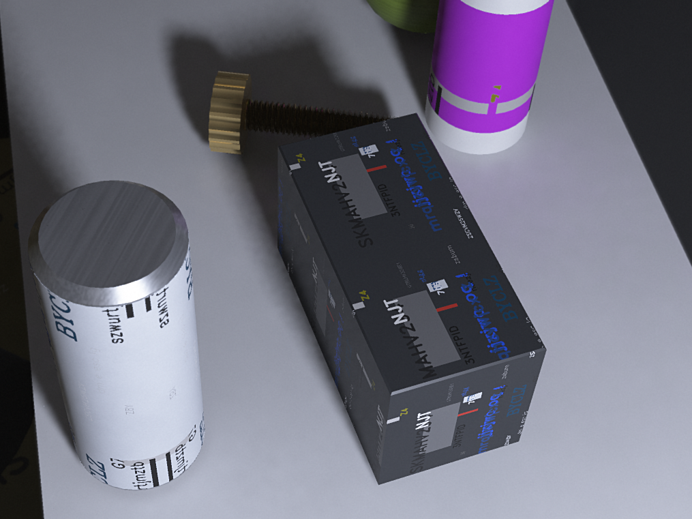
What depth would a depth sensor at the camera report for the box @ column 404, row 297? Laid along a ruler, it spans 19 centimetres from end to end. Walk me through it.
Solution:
Actual span ≈ 19.0 cm, as given
Endpoints: (340, 130), (478, 454)
Span in pixels = √((478 − 340)² + (454 − 130)²) = 352 px
Focal length ≈ 1300 px
Depth = focal length × actual span ÷ span in pixels = 1300 × 19.0 ÷ 352 = 70.2 cm
